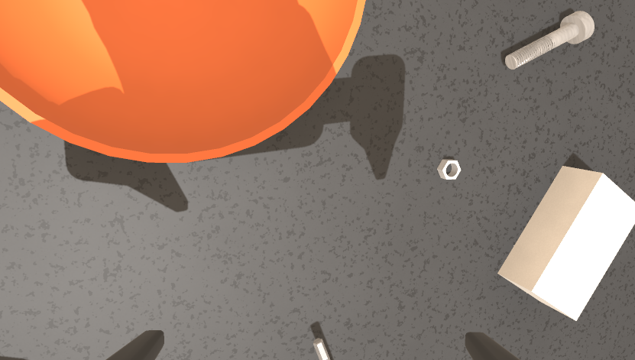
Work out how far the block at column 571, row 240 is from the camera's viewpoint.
~24 centimeters
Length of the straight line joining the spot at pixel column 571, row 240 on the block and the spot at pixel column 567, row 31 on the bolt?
~10.7 centimeters
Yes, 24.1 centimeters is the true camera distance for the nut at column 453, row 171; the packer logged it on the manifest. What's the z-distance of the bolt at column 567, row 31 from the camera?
~23.8 centimeters
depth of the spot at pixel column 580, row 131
~26.8 centimeters
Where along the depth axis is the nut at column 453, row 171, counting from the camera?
24.1 centimeters
